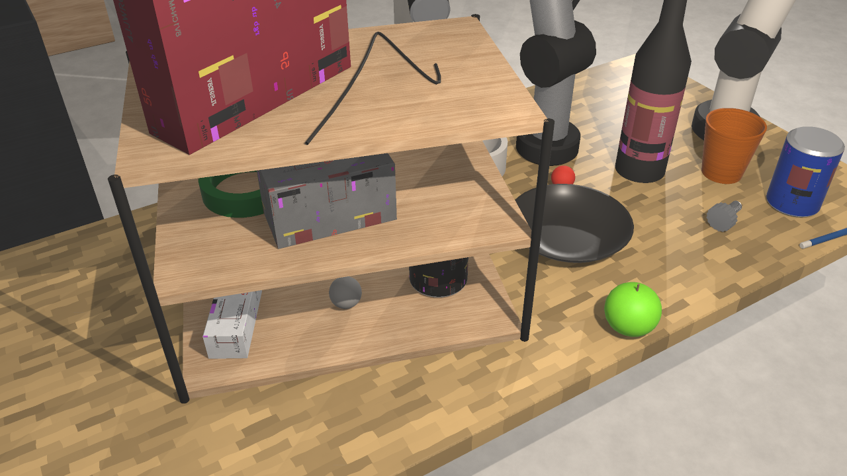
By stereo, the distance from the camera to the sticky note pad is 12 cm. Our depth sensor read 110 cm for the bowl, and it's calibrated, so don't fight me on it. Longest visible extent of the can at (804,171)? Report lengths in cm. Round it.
13 cm
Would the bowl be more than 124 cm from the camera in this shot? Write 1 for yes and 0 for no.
0
